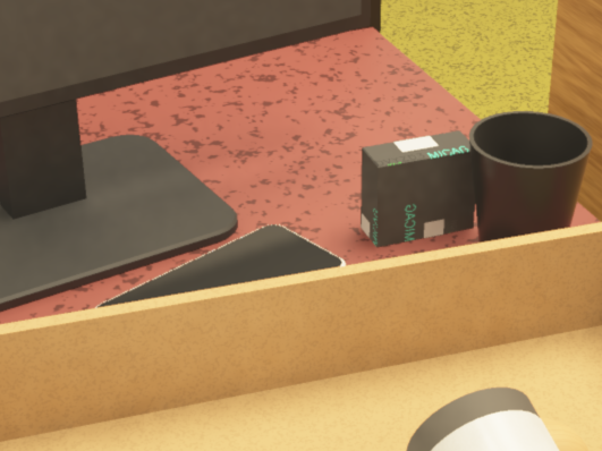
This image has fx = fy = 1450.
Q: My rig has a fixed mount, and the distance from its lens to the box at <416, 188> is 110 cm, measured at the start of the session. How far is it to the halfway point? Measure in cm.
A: 55 cm.
